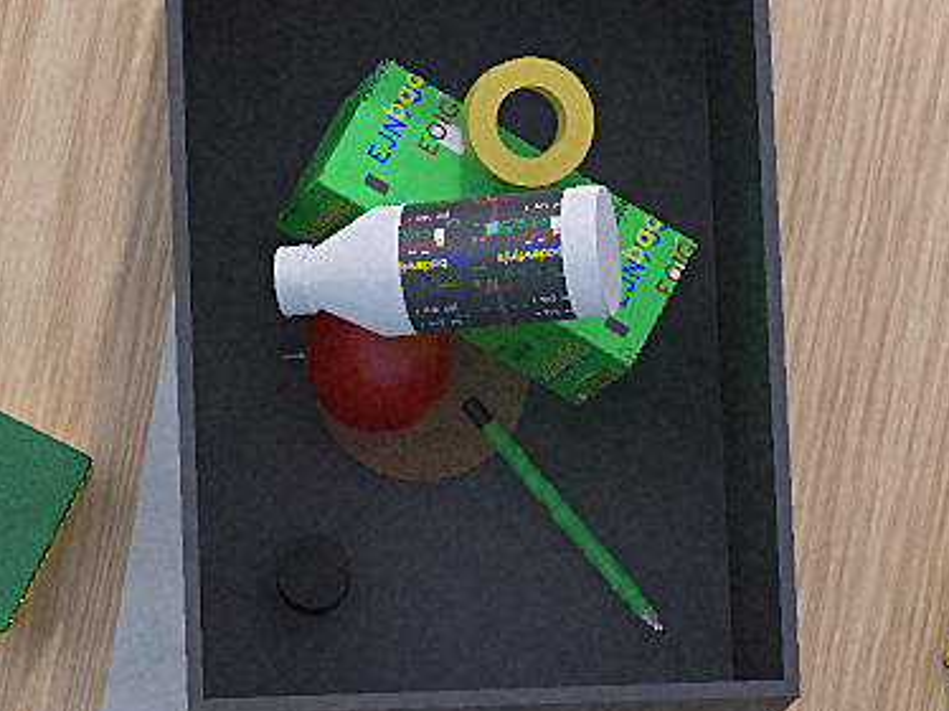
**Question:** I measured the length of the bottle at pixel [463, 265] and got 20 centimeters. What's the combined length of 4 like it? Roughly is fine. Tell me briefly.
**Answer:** Going by the figure you gave, it's 80 centimeters.

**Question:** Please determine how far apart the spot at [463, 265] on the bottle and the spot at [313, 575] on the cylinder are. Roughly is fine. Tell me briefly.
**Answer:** I get 30 centimeters.

